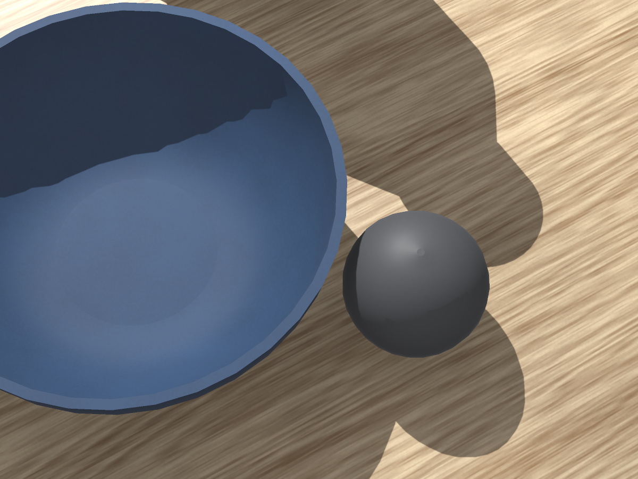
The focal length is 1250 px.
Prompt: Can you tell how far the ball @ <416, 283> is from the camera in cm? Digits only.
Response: 34.3

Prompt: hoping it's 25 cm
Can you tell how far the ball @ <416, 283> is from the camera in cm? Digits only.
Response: 34.3

